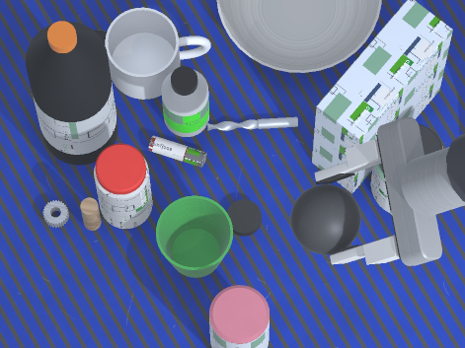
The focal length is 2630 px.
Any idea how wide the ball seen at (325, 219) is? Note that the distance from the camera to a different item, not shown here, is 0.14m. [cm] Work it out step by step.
Depth ≈ 267.2 cm
Endpoints: (300, 244), (350, 194)
Size in the image = sqrt((350 - 300)^2 + (244 - 194)^2) = 71 px
True size = depth * size in the image / focal length = 267.2 * 71 / 2630 = 7.2 cm
